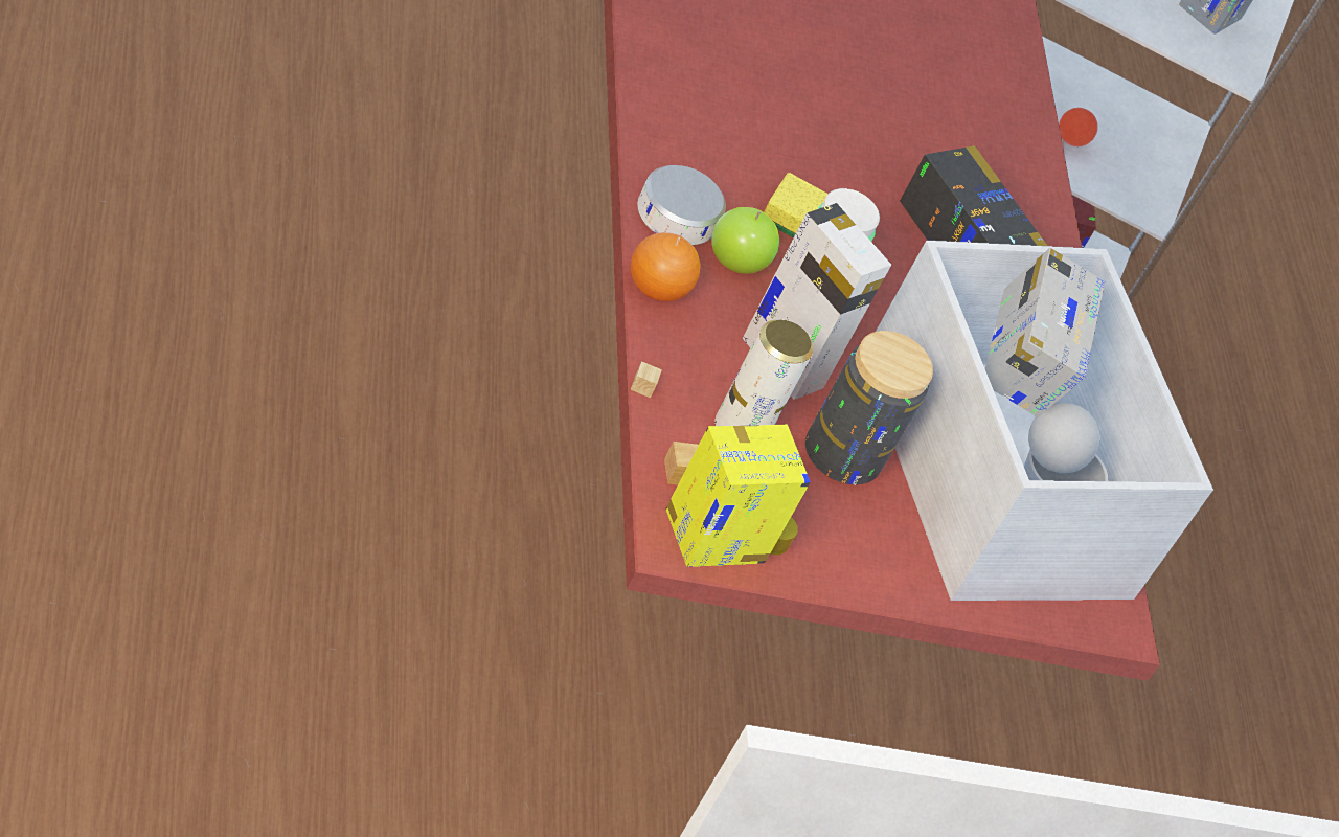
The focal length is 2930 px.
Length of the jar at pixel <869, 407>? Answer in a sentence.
It comes to about 0.16 m.
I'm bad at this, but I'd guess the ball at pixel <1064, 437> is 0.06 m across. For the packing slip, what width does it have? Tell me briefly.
Looks like 0.07 m.
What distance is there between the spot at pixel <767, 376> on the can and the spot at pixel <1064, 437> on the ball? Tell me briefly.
Around 0.29 m, point to point.
